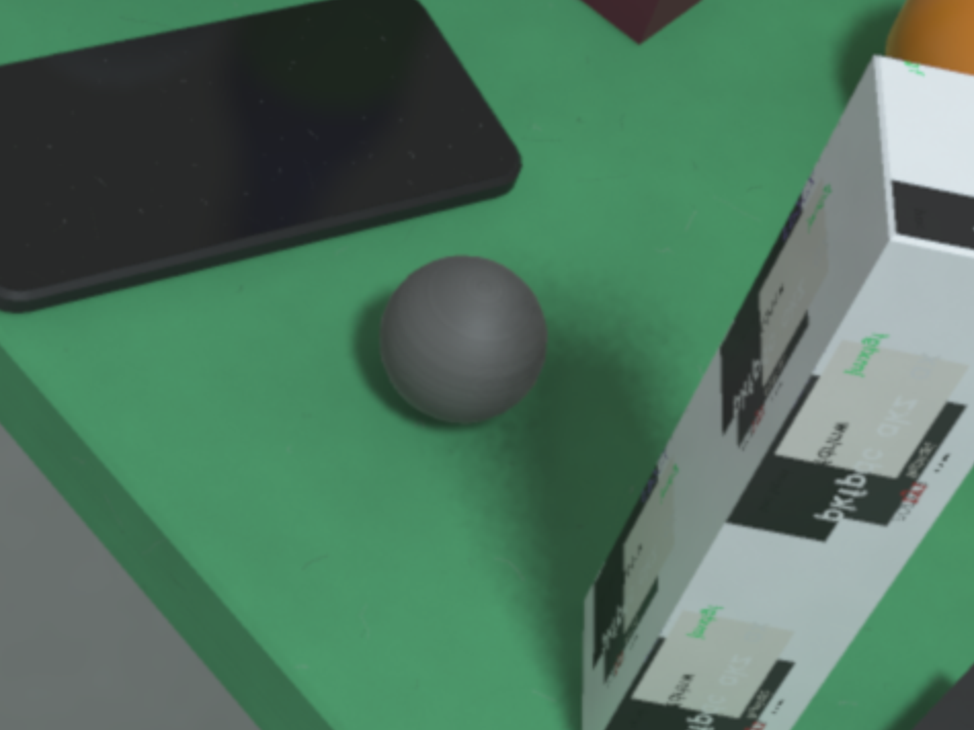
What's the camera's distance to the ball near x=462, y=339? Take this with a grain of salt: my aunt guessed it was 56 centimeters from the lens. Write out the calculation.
True span ≈ 3.9 cm
Edges: (380, 338), (546, 338)
Span in pixels = 546 - 380 = 166 px
Focal length ≈ 2600 px
Depth = focal length * true span / span in pixels = 2600 * 3.9 / 166 = 61.1 cm
